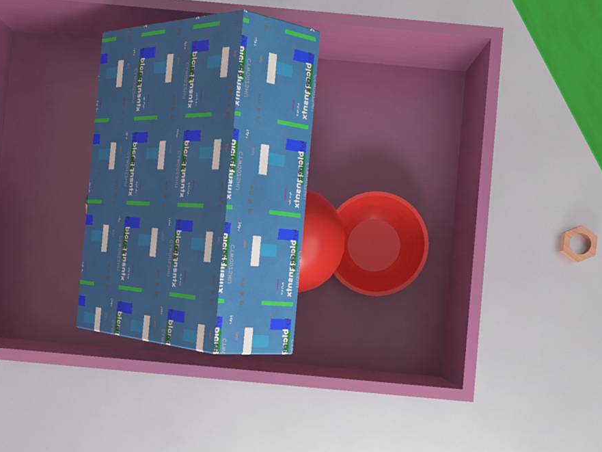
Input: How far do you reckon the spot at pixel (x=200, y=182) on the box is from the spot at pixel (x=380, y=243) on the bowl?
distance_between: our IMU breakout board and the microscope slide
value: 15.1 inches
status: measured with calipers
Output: roughly 9.4 inches
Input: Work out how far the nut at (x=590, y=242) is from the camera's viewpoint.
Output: roughly 34.7 inches
